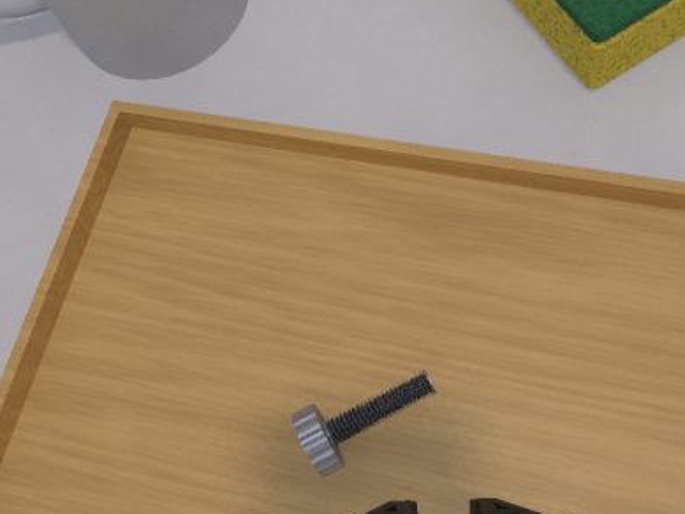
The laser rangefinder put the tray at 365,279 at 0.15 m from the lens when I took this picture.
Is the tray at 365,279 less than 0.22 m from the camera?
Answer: yes
